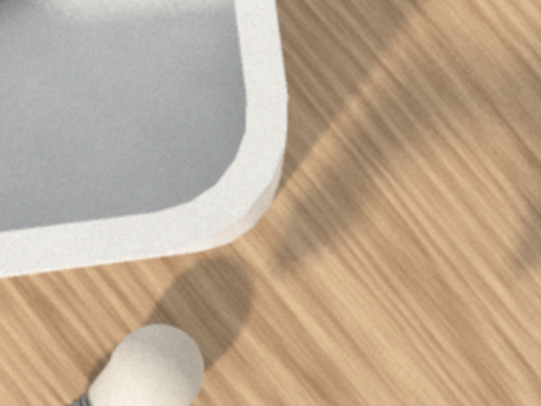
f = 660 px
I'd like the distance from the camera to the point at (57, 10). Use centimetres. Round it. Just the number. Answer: 18
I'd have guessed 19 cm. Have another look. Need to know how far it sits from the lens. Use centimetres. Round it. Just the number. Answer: 18
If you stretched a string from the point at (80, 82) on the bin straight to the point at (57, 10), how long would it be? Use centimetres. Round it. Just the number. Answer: 2
